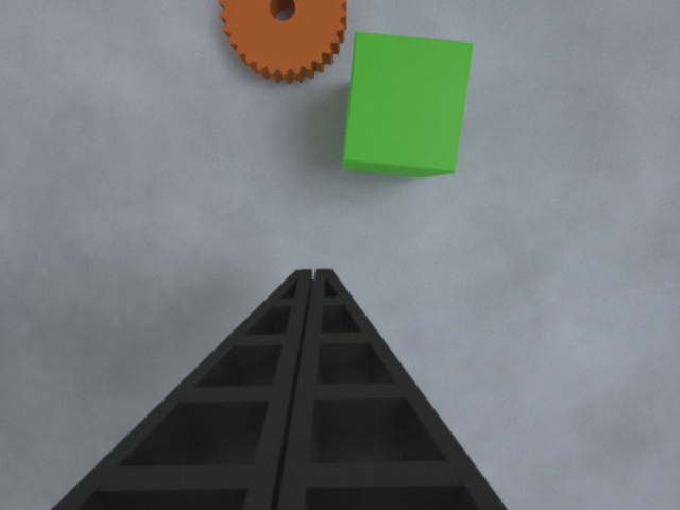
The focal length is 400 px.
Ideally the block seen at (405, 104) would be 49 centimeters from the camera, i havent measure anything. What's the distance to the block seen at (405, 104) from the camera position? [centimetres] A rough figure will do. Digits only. 11
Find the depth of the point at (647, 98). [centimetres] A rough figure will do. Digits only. 16
